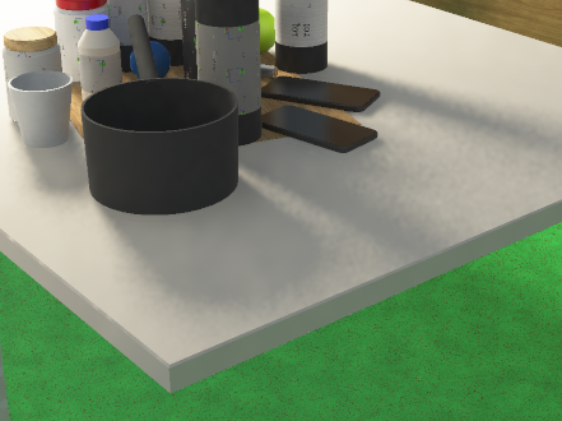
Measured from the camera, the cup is 1.35 meters away.
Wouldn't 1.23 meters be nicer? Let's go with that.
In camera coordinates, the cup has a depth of 1.35 meters.
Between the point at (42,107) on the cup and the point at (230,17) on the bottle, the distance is 0.25 meters.
